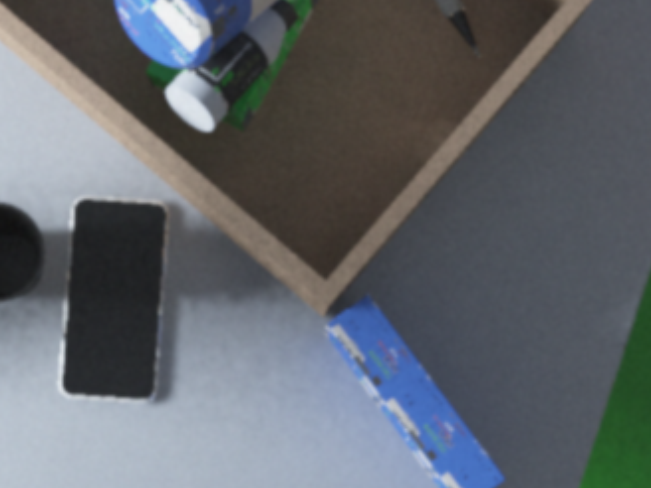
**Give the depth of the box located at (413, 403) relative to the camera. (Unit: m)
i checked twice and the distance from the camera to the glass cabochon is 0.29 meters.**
~1.76 meters

